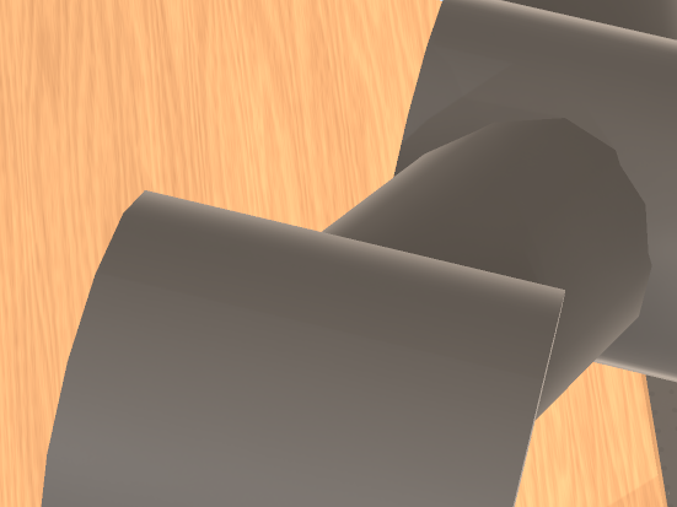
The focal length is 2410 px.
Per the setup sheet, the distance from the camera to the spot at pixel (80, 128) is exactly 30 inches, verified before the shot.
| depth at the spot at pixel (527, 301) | 15 inches |
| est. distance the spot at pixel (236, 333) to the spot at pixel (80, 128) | 15.8 inches |
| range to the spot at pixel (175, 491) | 14.5 inches |
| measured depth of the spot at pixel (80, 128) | 30 inches |
